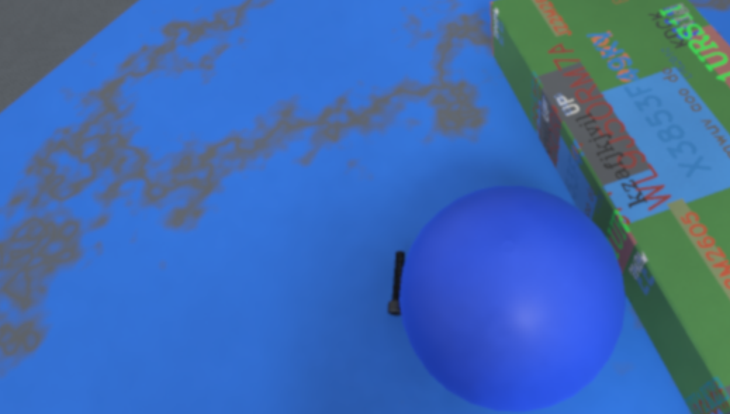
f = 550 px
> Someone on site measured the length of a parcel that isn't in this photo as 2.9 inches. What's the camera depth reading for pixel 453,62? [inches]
~10.4 inches
